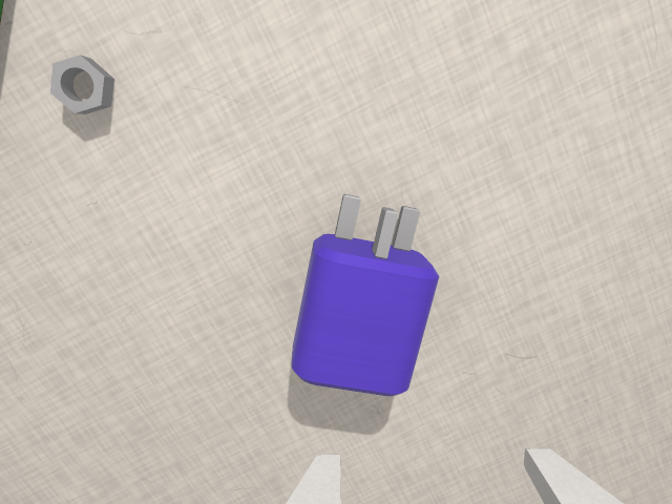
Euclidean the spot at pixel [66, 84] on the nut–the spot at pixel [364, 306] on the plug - 123 mm
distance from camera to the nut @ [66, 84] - 153 mm
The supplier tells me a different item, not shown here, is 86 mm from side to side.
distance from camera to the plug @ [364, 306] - 149 mm
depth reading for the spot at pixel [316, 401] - 194 mm
